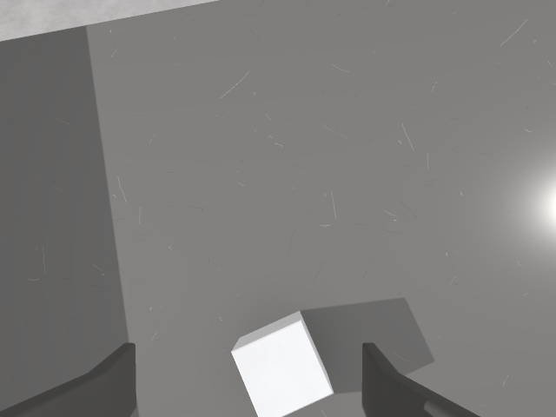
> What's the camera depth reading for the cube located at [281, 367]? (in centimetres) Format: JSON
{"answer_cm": 24.8}
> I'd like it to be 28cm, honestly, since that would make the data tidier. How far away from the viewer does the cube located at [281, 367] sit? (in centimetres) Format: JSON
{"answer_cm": 24.8}
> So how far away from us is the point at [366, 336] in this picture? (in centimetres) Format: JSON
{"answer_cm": 29.4}
